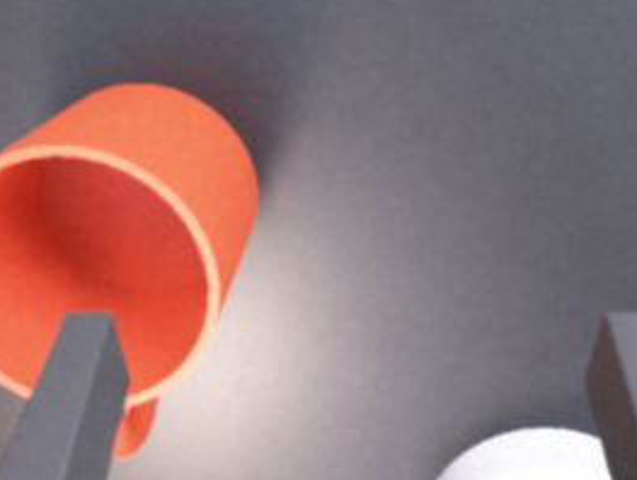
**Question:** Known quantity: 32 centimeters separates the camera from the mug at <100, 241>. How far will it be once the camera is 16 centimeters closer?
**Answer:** That would be 16 centimeters.

